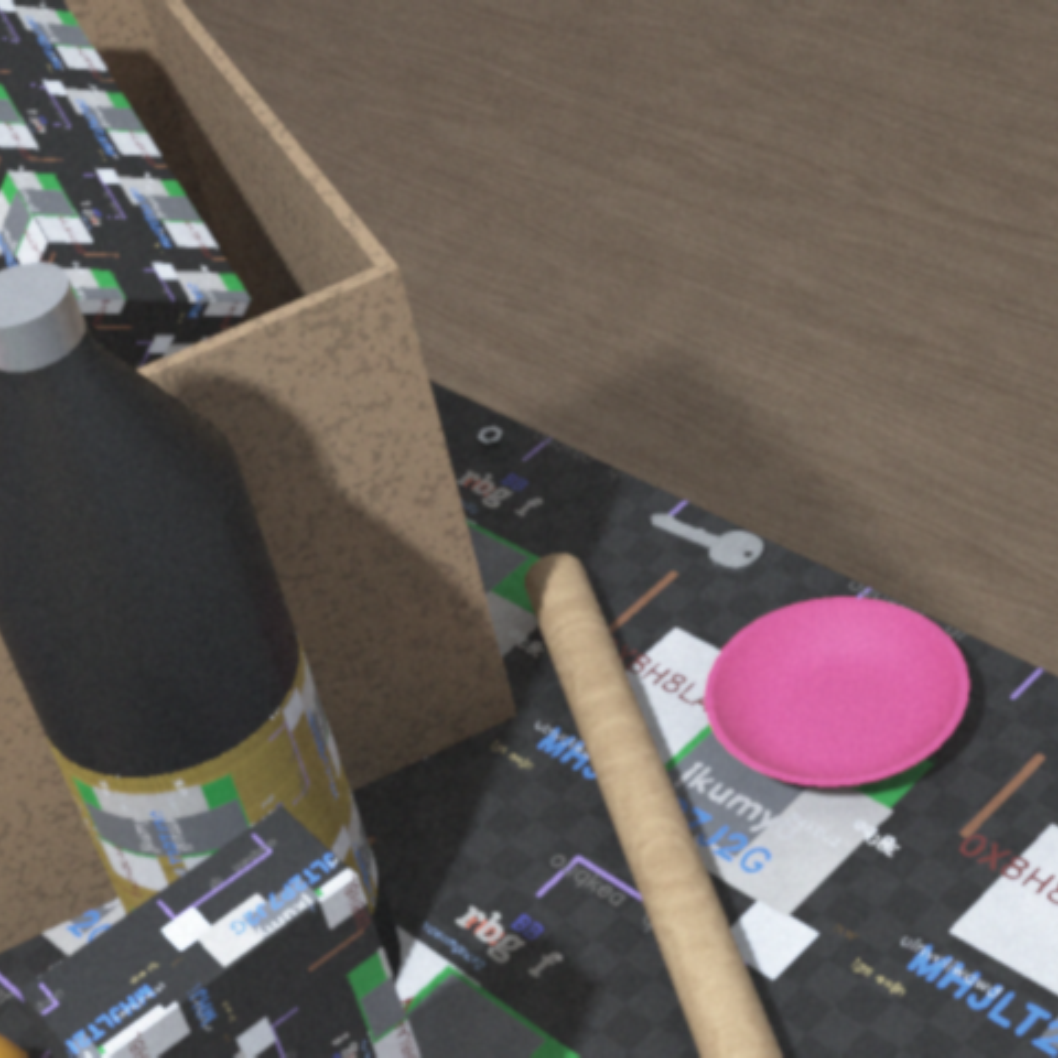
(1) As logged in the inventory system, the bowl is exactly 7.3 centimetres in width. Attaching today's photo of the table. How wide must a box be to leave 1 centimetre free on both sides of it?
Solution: It works out to 9.3 centimetres.
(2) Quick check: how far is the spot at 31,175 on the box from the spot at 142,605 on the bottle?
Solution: The vector from the spot at 31,175 on the box to the spot at 142,605 on the bottle has a length of 17.1 centimetres.
